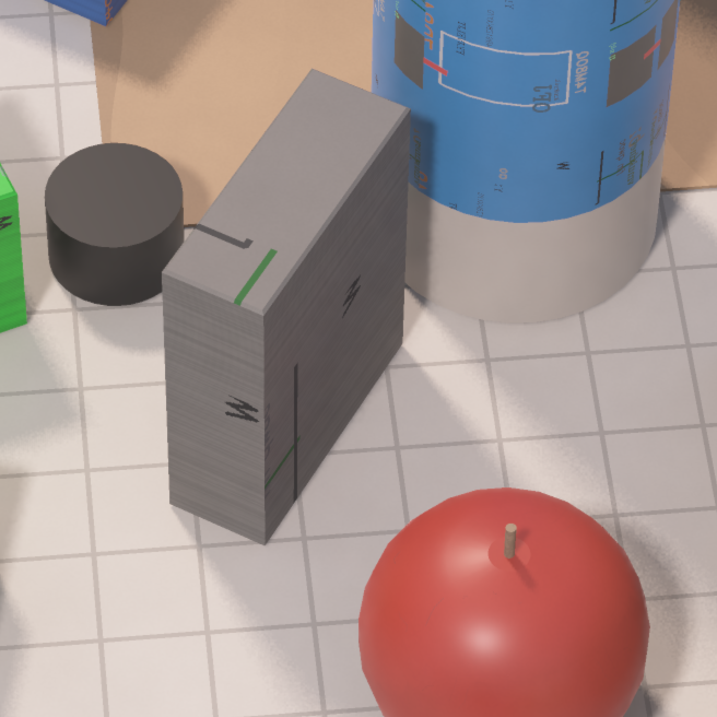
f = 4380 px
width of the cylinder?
1.4 inches
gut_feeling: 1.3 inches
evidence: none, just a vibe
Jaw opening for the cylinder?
1.4 inches
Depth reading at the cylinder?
43.9 inches
